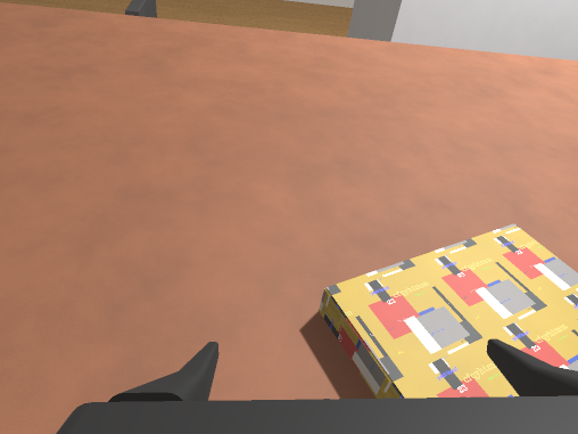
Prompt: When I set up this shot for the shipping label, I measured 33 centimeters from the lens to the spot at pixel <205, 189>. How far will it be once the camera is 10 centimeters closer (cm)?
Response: 23 centimeters.

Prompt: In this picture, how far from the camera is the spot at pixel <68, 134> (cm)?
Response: About 36.5 centimeters.

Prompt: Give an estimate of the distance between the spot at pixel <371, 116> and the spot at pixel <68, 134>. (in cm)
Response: About 30.3 centimeters.

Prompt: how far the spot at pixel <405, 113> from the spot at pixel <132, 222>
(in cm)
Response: About 33.3 centimeters.

